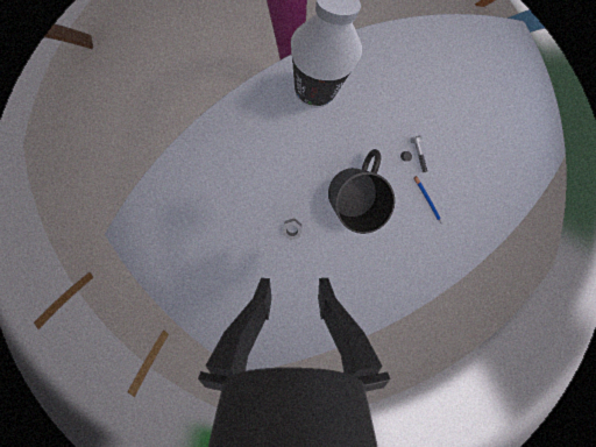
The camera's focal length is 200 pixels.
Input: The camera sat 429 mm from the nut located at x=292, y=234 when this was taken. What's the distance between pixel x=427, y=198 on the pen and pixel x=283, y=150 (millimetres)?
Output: I get 352 mm.
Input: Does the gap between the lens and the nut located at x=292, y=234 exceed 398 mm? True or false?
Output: true
